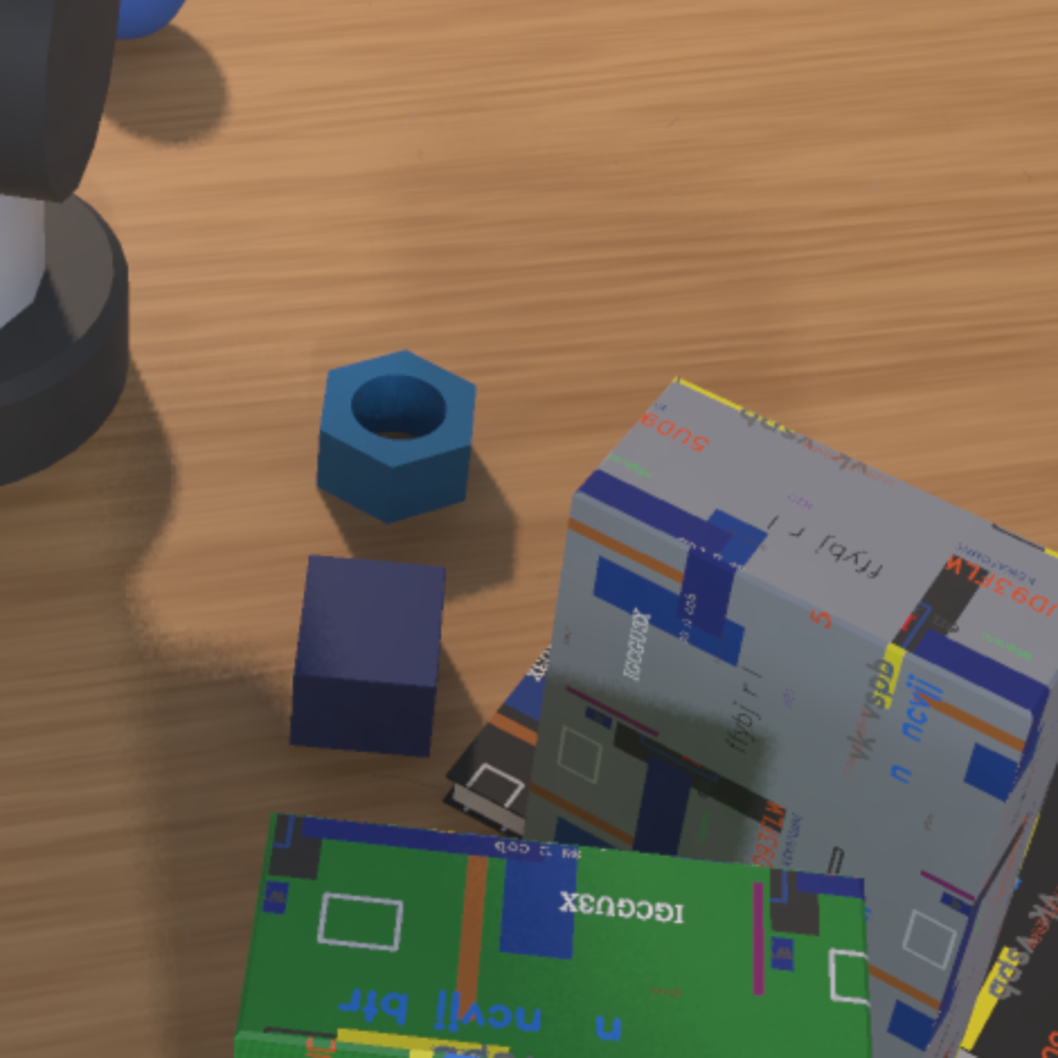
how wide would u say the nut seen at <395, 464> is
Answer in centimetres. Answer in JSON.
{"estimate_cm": 3.8}

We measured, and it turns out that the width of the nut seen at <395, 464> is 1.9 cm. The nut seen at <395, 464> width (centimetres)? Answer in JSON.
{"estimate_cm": 1.9}

